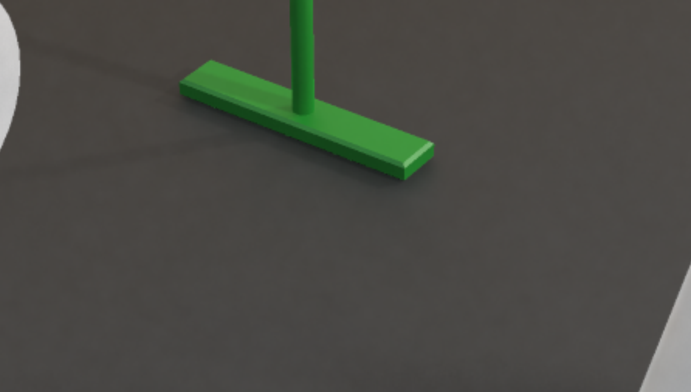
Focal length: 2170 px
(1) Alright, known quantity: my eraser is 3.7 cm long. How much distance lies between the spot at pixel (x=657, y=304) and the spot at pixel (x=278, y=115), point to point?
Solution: 25.7 cm.
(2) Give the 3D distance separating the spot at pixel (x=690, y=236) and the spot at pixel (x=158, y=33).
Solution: 37 cm.
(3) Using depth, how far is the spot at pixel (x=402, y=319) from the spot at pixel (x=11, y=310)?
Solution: 20.2 cm.
